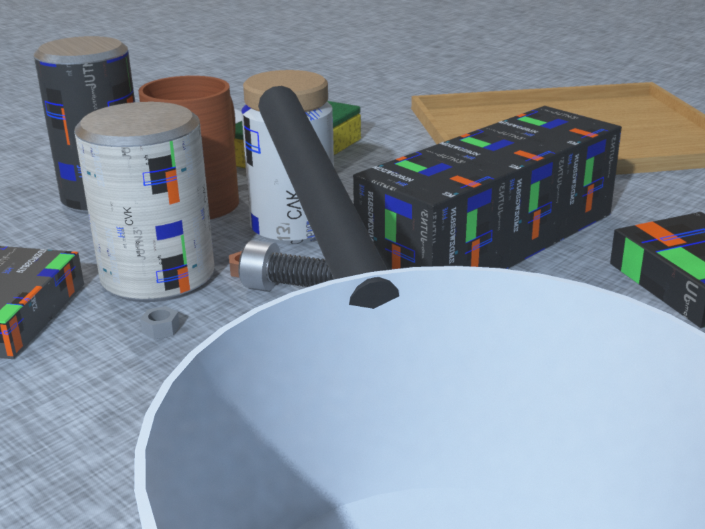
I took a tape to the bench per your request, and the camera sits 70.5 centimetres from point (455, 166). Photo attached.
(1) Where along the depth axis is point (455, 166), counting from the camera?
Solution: Point (455, 166) sits 70.5 centimetres from the camera.
